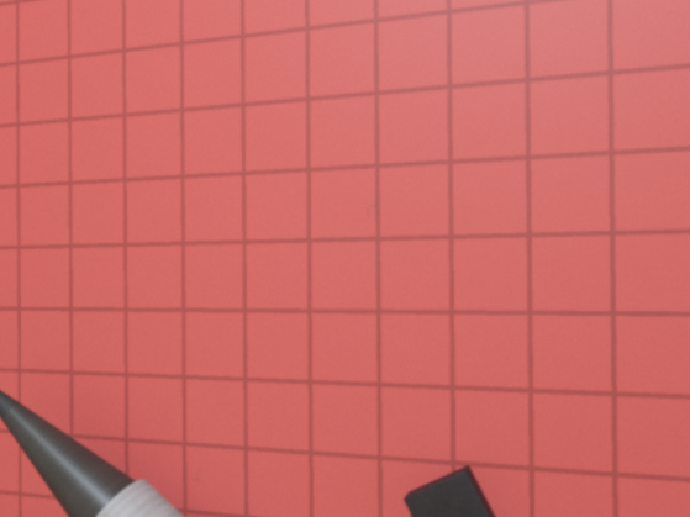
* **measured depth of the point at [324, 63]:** 139 mm
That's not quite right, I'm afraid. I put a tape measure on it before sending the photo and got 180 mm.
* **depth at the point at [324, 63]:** 180 mm
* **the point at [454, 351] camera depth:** 170 mm
